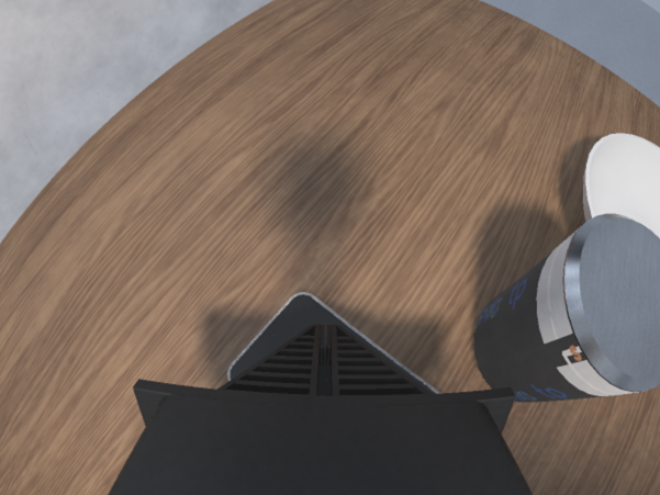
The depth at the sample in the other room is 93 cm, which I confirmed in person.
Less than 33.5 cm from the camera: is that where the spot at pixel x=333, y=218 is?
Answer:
Yes
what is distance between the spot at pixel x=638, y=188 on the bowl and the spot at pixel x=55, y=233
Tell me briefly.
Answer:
About 51.6 cm apart.
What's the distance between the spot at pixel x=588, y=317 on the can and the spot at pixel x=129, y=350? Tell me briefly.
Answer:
25.2 cm
